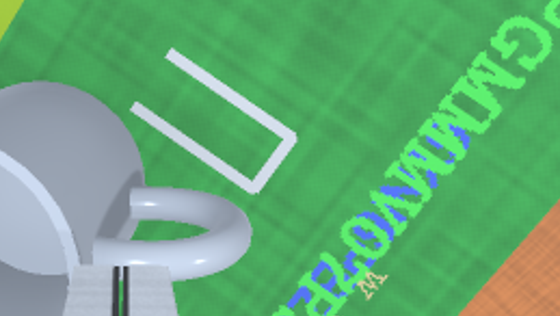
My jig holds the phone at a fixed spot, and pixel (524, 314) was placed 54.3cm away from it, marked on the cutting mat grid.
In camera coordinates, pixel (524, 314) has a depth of 54.3cm.
